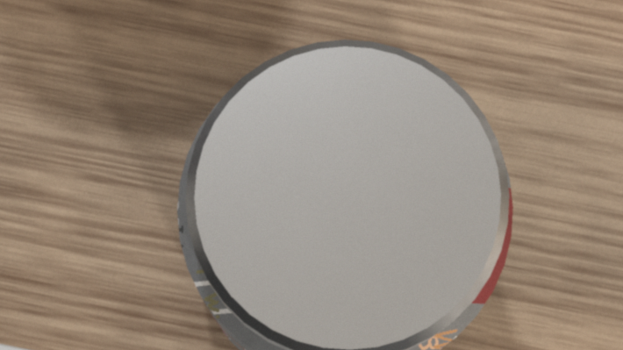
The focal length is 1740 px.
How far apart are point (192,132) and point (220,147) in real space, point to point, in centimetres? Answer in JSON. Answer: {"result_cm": 9.7}
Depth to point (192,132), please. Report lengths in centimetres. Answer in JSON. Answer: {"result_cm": 46.7}
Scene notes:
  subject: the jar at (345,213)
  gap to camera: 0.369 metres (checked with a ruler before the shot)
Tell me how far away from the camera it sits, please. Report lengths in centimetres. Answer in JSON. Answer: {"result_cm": 36.9}
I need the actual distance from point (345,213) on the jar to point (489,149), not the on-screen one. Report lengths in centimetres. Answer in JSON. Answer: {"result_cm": 3.4}
